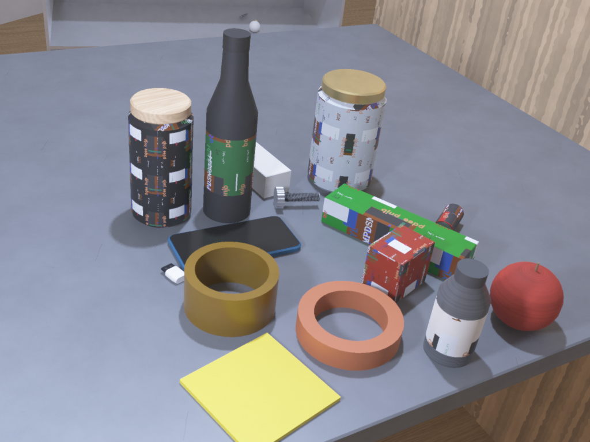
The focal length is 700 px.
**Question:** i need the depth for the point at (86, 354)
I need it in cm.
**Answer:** Roughly 66.1 centimetres.

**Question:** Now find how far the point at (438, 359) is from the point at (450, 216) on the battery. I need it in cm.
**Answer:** Roughly 24.1 centimetres.

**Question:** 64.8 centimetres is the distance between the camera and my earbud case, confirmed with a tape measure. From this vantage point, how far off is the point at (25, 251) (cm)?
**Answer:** Roughly 77.8 centimetres.

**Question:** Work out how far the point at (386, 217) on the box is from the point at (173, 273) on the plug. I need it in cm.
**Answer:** Roughly 26.2 centimetres.

